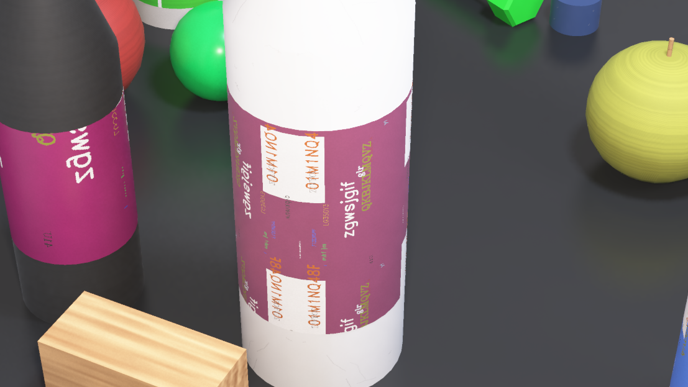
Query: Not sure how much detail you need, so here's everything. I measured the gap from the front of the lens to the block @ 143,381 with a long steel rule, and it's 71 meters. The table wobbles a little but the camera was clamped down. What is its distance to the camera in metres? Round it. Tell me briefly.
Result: 71 meters can't be right. It looks like about 0.61 meters.
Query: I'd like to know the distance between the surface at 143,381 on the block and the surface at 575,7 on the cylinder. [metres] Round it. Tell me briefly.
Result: ~0.41 meters
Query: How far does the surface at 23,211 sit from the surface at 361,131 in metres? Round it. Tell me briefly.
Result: Around 0.18 meters, point to point.
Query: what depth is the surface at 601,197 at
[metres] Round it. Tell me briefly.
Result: 0.78 meters.
